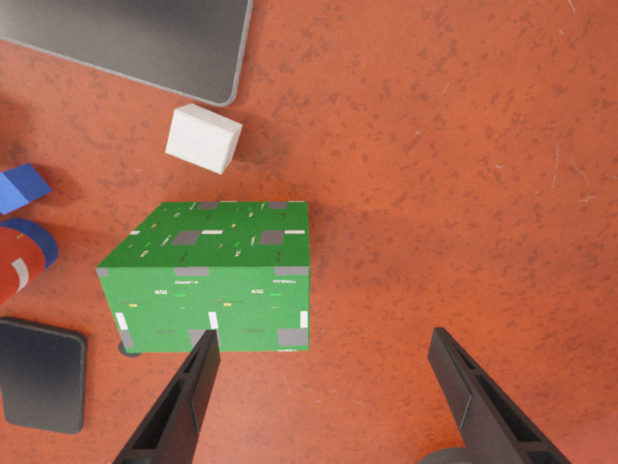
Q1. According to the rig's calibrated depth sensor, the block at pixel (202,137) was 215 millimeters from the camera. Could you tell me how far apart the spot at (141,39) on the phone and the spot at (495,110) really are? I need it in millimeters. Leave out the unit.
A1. 263

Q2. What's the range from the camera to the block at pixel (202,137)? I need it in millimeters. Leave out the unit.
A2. 215

